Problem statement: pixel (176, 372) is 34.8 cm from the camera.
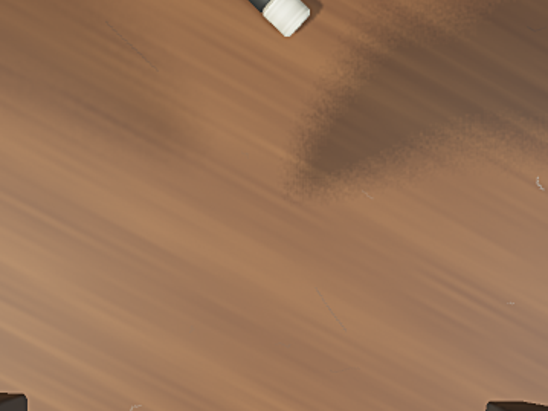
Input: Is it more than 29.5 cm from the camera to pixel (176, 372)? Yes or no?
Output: yes
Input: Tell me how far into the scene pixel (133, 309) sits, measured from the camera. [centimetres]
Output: 34.5 cm
